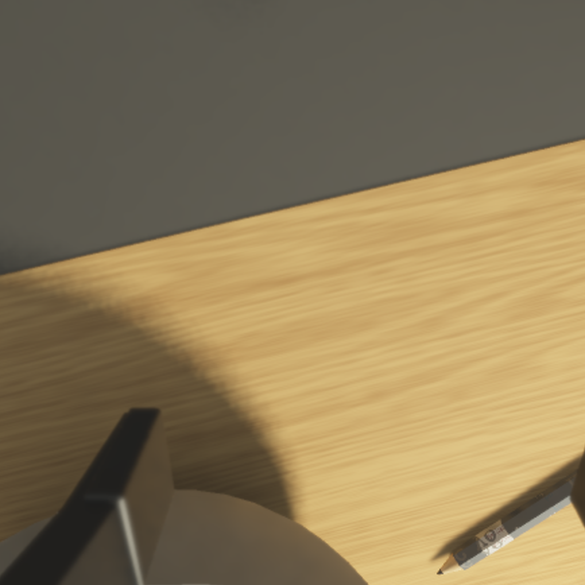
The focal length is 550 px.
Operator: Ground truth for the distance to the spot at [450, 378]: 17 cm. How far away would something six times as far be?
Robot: That comes to 102 cm.
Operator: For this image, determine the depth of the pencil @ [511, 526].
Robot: That's 19.8 cm.
